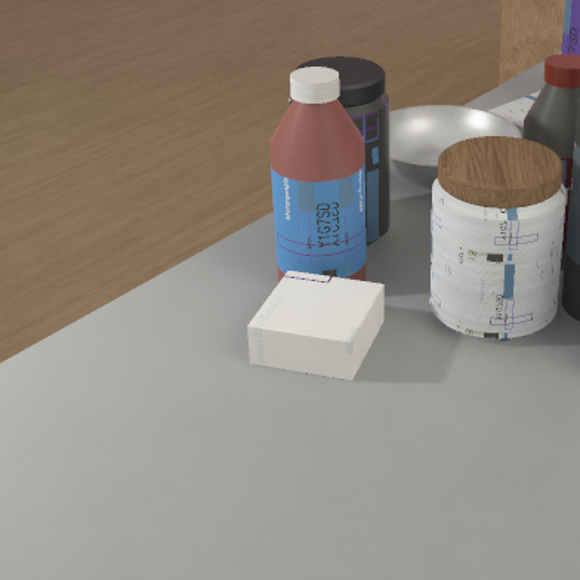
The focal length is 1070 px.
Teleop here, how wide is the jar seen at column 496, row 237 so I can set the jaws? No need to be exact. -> approximately 8 cm
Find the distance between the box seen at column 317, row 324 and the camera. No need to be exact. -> approximately 62 cm
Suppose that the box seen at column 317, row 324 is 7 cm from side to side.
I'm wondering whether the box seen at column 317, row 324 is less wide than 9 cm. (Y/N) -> Y
